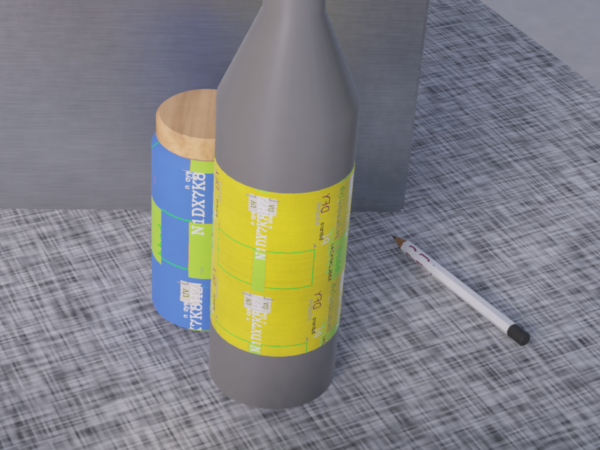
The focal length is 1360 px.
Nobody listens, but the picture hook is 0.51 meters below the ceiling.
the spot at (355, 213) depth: 0.957 meters
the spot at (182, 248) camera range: 0.799 meters
